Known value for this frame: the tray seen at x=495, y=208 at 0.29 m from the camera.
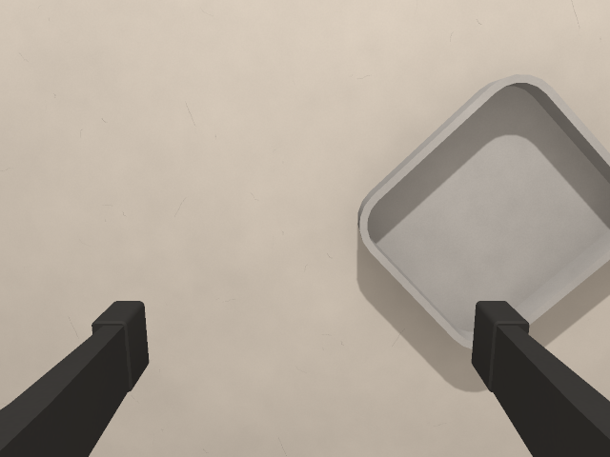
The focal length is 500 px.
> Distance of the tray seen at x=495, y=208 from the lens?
0.29 m.
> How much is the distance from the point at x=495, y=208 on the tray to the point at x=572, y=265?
0.056 m.
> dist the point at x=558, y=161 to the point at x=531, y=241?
0.048 m.
